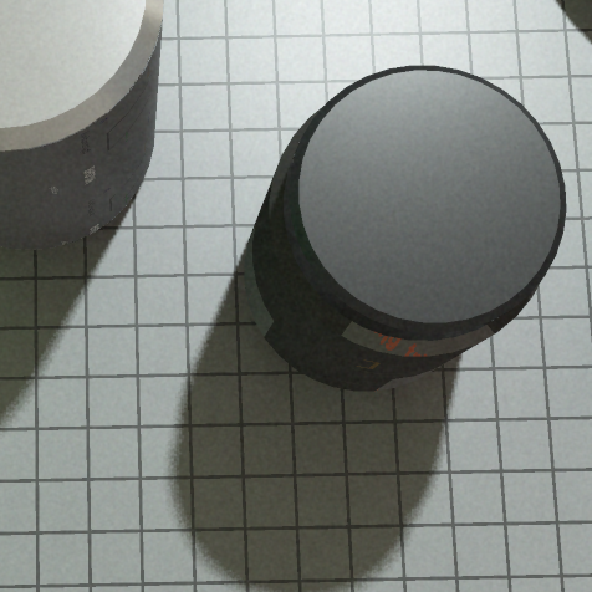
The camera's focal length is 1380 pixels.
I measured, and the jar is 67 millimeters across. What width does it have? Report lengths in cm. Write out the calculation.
Actual size ≈ 6.7 cm, as given
No estimate is needed, so the answer is 6.7 cm.
